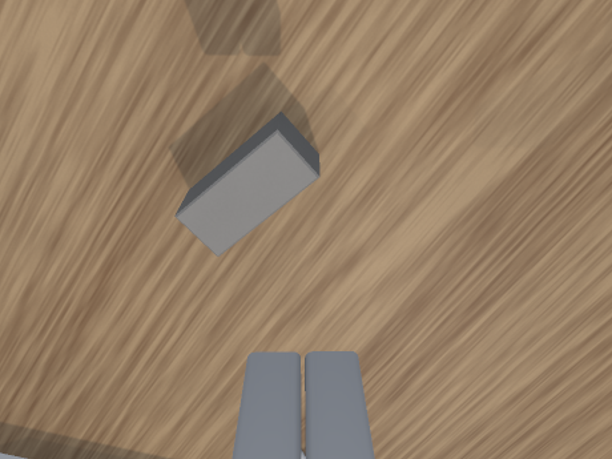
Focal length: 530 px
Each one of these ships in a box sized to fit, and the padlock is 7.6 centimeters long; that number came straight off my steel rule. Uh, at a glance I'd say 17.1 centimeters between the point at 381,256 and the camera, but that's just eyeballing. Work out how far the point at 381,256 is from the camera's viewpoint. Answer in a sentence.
That's 19.8 centimeters.

